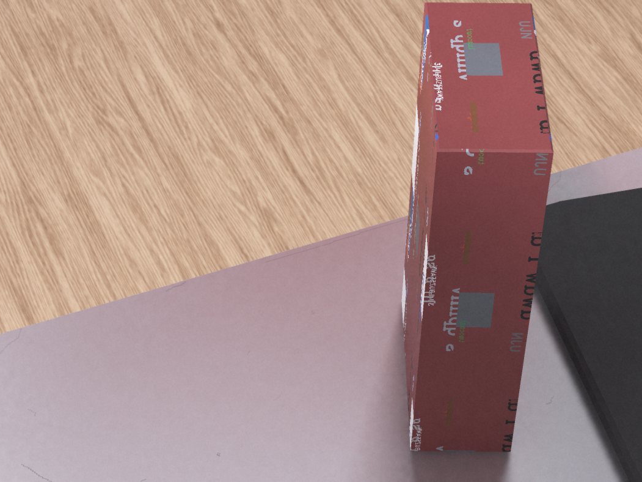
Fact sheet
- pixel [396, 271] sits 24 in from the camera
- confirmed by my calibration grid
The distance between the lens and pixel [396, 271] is 24 in.
